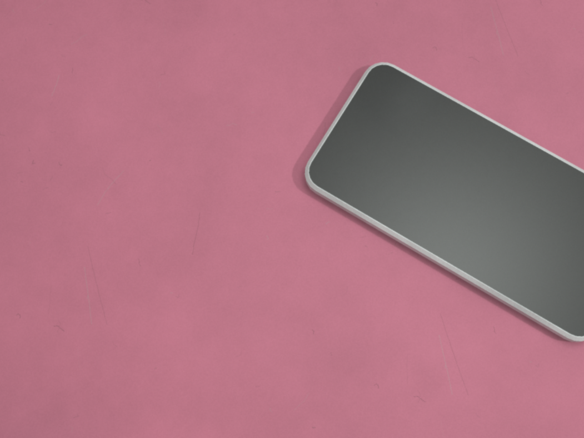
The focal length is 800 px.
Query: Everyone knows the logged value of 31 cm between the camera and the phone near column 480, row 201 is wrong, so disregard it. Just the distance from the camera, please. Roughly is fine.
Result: Approximately 37 cm
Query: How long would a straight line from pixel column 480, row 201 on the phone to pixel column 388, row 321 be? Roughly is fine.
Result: Approximately 7 cm
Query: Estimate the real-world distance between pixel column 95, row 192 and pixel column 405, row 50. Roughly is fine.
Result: Approximately 17 cm
